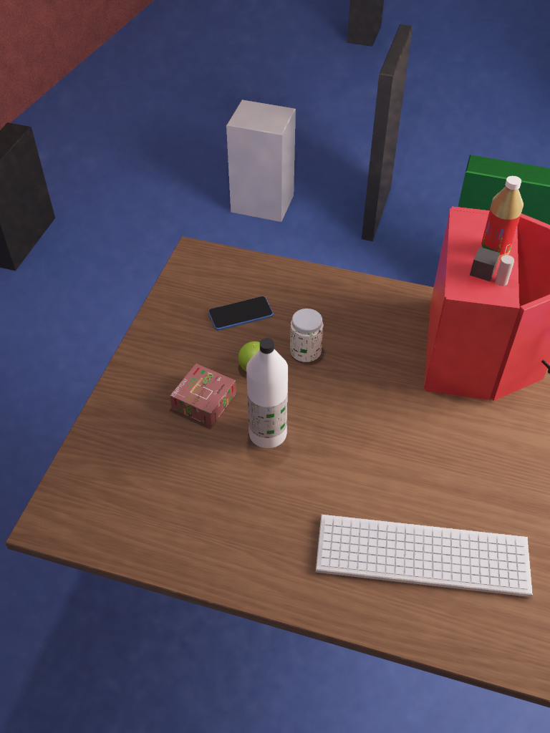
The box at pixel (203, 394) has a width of 0.12 m.
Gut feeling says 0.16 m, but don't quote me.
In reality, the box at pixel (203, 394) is 0.12 m wide.
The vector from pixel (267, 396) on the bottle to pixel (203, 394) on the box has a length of 0.24 m.
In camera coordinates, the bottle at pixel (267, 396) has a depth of 1.7 m.
